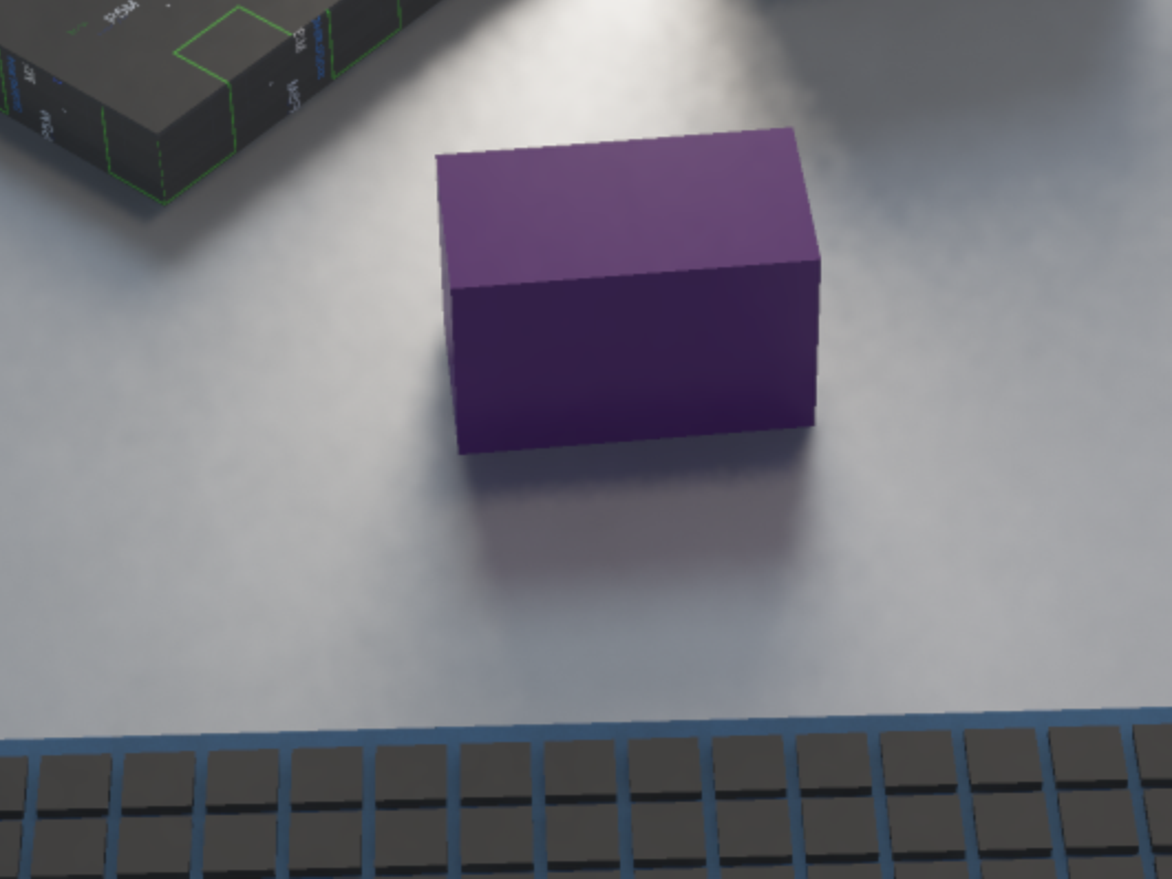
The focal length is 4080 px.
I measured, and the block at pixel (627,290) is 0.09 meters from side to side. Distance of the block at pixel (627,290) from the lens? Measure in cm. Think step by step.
True size = 9.0 cm (given)
Opposite edges: (444, 305), (819, 275)
Size in pixels = sqrt((819 - 444)**2 + (305 - 275)**2) = 376 px
Depth = focal length * true size / size in pixels = 4080 * 9.0 / 376 = 97.7 cm
